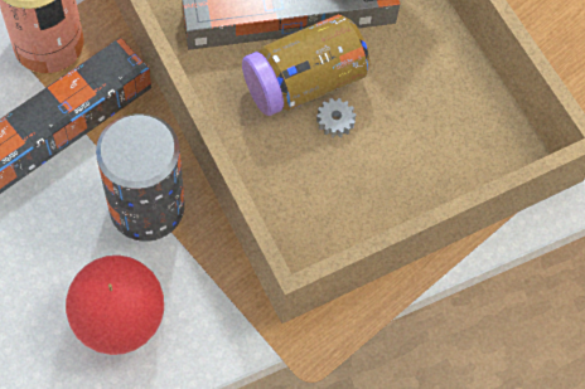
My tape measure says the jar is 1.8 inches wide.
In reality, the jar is 1.8 inches wide.
